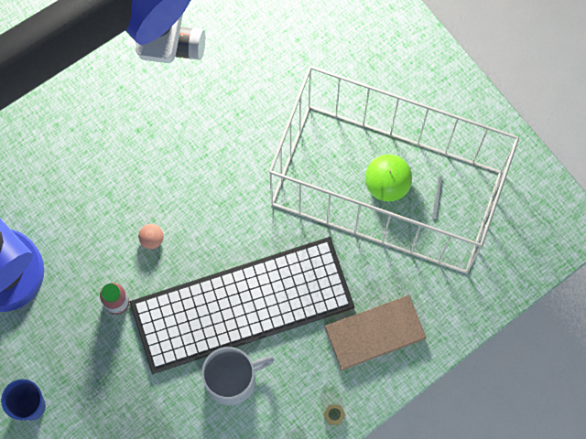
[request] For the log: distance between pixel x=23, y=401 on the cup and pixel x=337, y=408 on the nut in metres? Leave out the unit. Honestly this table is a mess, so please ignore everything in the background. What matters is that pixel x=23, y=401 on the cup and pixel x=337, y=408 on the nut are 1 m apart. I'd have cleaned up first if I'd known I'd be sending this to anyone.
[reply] 1
